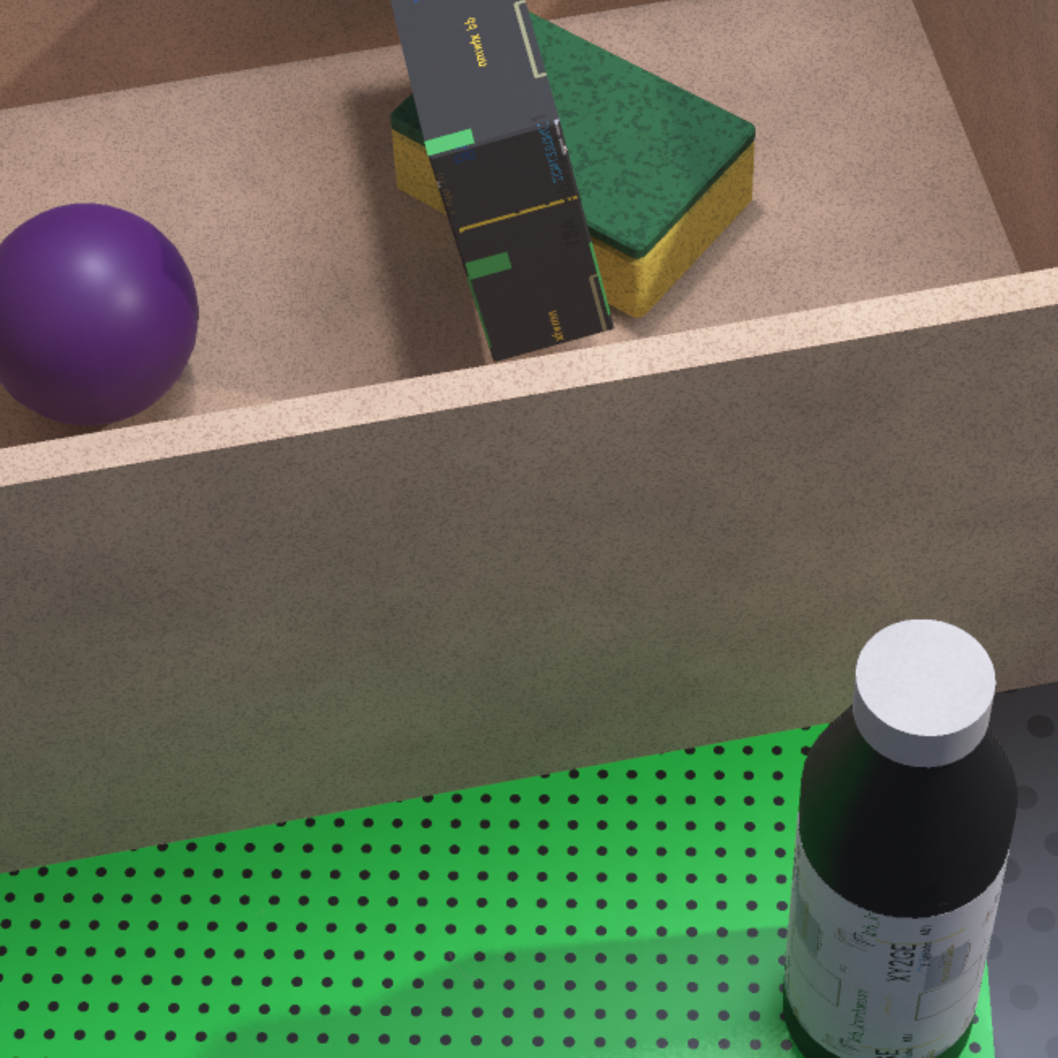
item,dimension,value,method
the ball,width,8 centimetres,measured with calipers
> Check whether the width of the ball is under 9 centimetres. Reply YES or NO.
YES
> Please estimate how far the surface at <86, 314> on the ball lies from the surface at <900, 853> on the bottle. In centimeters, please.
38 centimetres
